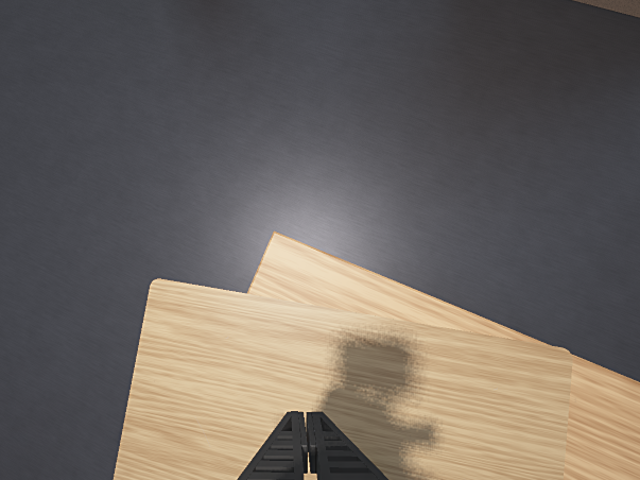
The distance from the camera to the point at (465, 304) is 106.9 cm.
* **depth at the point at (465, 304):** 106.9 cm
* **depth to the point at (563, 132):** 112 cm
